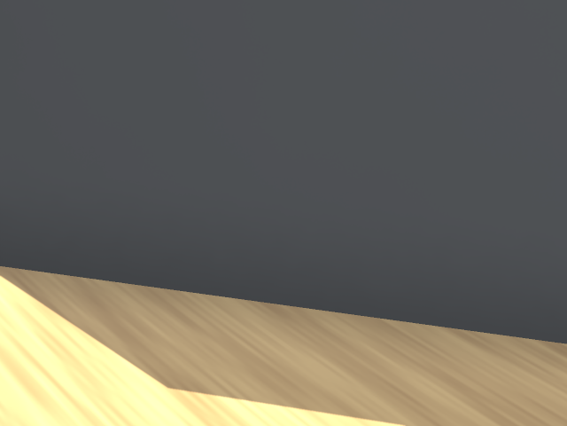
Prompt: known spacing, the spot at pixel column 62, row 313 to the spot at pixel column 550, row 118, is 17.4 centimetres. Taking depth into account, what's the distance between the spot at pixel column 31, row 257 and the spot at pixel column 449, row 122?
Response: About 16.4 centimetres.

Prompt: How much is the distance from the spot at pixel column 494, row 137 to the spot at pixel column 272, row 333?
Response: About 9.7 centimetres.

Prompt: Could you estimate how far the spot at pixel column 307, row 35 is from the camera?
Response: About 43.9 centimetres.

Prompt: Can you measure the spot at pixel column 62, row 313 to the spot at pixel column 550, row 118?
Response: 17.4 centimetres.

